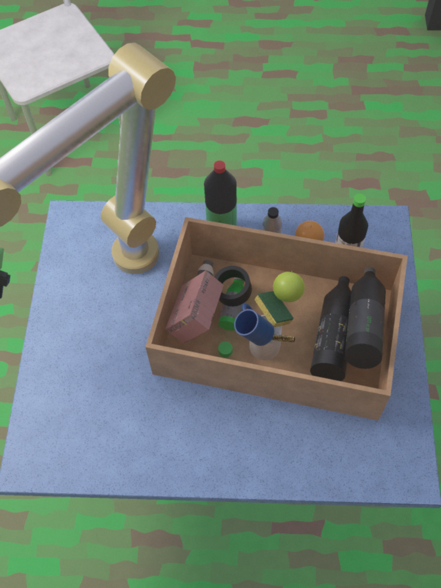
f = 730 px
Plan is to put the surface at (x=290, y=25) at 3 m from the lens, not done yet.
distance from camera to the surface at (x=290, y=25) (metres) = 3.6
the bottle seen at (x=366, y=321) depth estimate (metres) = 1.8
